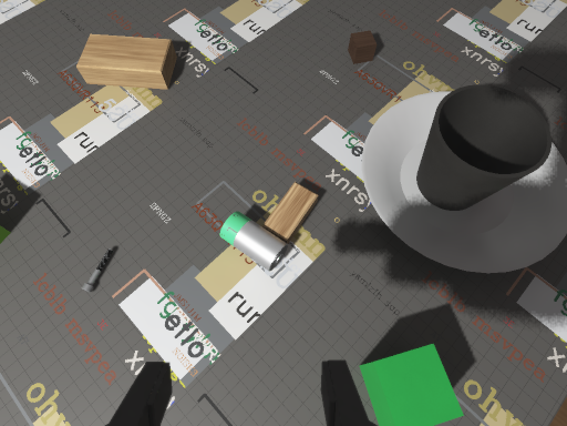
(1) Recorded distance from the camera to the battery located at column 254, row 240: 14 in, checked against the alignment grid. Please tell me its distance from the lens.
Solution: The depth is 14 in.
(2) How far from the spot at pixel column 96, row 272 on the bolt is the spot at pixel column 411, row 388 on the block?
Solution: Straight line: 11.8 in.
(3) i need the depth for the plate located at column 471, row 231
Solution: It's 15.3 in away.
